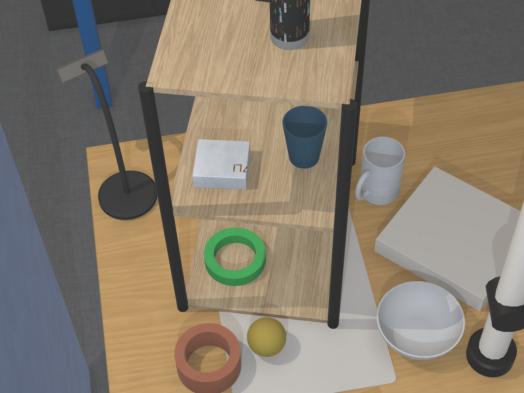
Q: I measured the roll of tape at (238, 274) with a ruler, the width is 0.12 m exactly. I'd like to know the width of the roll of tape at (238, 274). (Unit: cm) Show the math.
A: Real size = 12.0 cm (given)
So the width is 12.0 cm.
